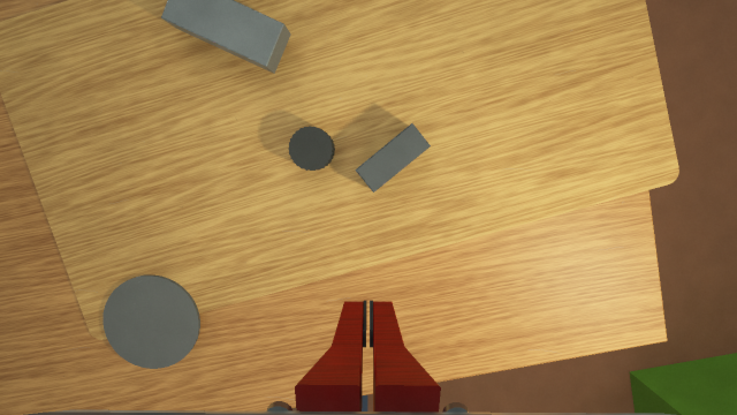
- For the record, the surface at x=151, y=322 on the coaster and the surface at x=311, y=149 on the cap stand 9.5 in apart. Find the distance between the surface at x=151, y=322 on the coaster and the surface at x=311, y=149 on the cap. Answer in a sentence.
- I'll go with the given 9.5 in.
